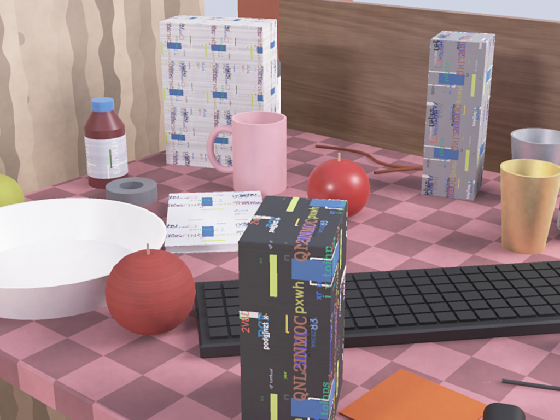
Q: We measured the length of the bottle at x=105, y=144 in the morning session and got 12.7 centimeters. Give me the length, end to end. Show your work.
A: Actual span ~ 12.7 cm (your figure)
No estimate is needed, so the answer is 12.7 cm.
